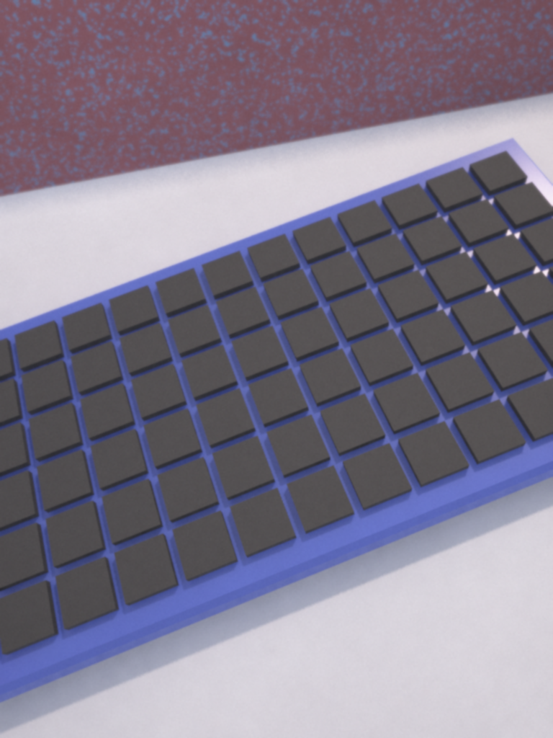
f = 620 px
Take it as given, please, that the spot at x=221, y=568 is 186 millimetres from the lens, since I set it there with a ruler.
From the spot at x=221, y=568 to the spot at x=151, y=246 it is 146 millimetres.
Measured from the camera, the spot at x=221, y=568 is 186 millimetres away.
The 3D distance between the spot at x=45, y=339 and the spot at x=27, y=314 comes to 36 millimetres.
